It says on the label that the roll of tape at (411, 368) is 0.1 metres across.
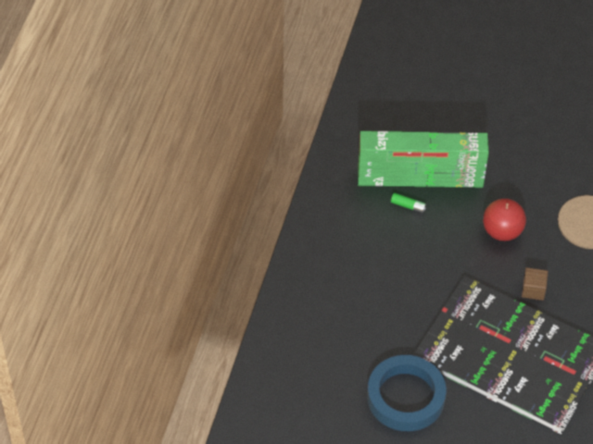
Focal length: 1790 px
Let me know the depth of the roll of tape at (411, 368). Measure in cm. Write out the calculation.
Real size ≈ 10.0 cm (your figure)
Edge pixels: (368, 393), (445, 393)
Size in pixels = 445 - 368 = 77 px
Depth = focal length × real size / size in pixels = 1790 × 10.0 / 77 = 232.5 cm
